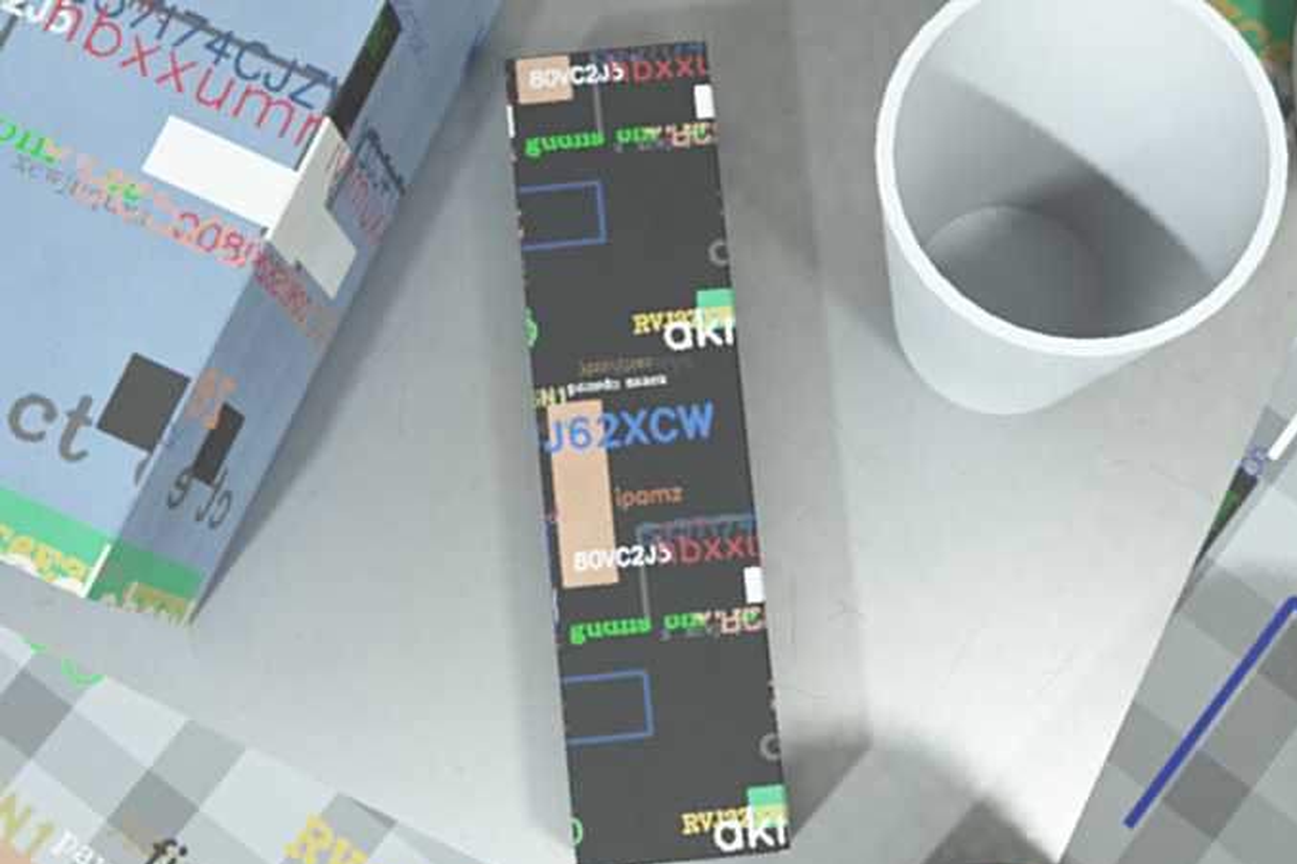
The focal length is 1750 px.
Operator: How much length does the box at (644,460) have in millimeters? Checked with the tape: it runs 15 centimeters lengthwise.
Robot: 150 millimeters
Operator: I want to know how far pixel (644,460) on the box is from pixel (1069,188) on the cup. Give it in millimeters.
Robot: about 99 millimeters
